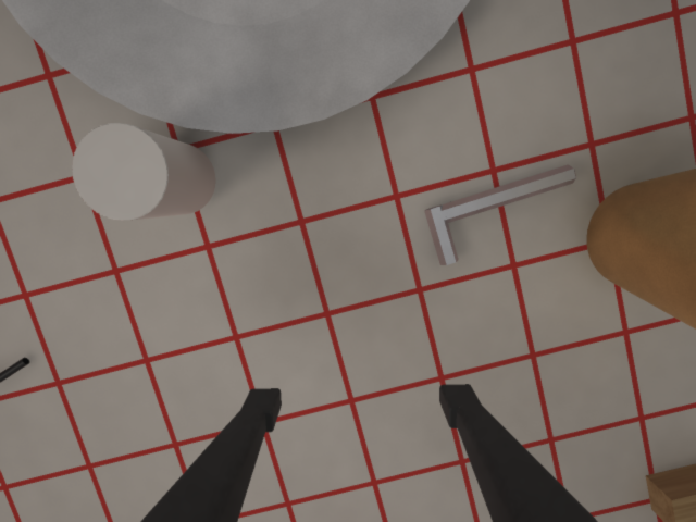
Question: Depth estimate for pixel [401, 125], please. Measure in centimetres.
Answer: Around 22.5 cm.

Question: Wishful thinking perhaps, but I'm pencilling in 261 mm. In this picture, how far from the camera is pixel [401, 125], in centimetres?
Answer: 22.5 cm from the camera.

